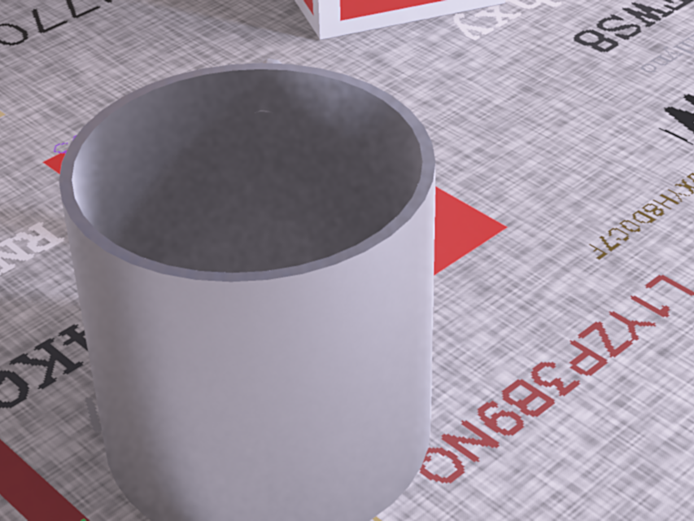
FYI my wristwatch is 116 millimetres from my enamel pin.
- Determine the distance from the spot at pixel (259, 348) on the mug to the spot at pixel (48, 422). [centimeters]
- ~10.3 cm
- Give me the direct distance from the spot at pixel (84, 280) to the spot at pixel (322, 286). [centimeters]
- ~5.9 cm
